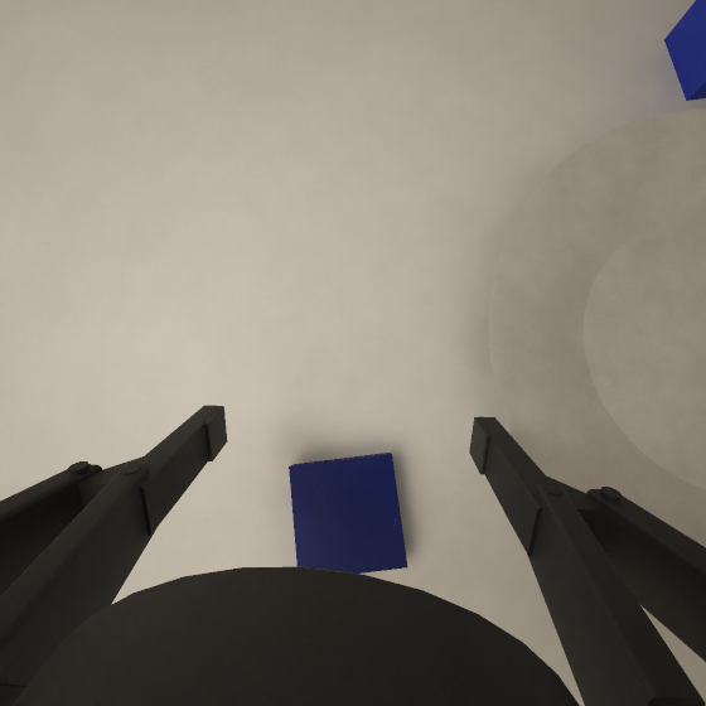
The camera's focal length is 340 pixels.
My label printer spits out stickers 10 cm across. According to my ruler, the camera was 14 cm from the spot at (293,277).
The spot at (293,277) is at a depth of 14 cm.
